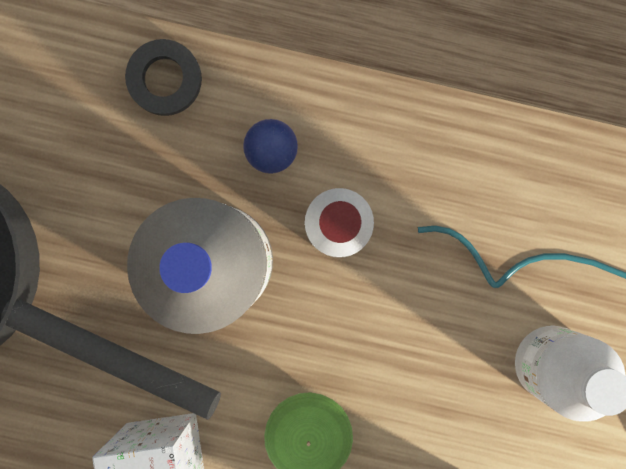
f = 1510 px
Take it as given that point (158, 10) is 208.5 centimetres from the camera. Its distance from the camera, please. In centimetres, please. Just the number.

208.5

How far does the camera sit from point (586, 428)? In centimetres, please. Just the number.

135.7

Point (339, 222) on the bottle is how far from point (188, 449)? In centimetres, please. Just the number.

22.8

